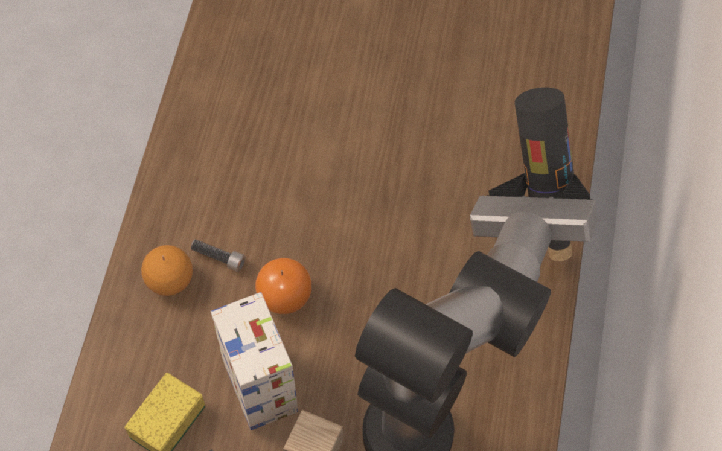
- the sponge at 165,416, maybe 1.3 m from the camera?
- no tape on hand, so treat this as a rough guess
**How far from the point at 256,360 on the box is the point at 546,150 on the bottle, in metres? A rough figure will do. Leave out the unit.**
0.4

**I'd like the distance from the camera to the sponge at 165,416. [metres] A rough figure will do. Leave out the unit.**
1.6

